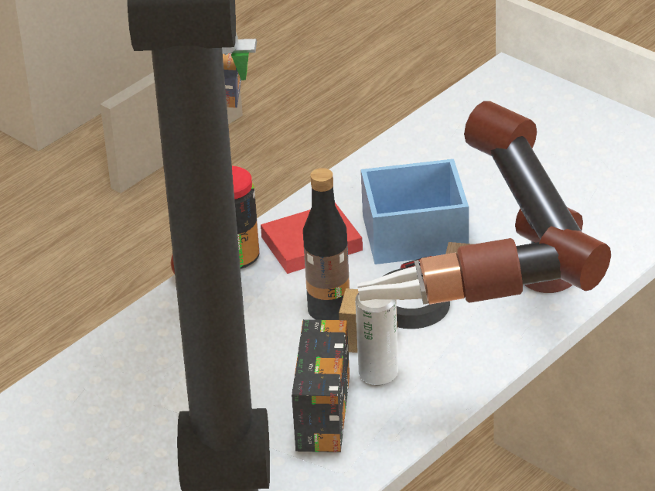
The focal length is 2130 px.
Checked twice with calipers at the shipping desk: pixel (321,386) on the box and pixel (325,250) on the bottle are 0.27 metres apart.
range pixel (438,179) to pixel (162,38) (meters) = 1.13
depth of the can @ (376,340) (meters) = 3.08
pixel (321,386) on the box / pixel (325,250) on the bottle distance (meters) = 0.27
